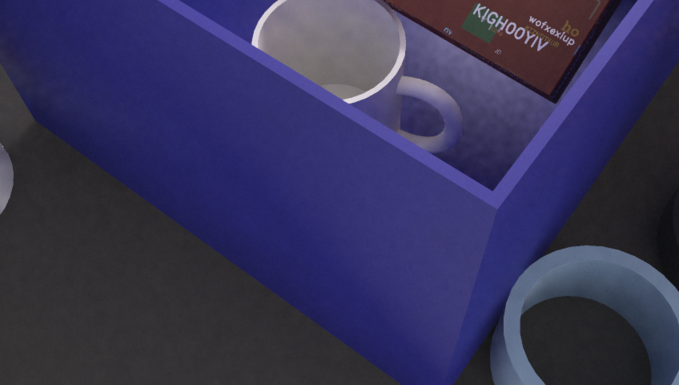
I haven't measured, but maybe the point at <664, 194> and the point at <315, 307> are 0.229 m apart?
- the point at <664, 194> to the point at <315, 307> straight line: 0.217 m.
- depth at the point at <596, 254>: 0.415 m.
